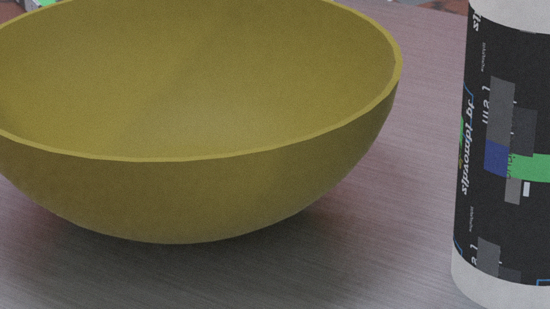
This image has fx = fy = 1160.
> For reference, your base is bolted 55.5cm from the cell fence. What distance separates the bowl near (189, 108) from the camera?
56.4cm
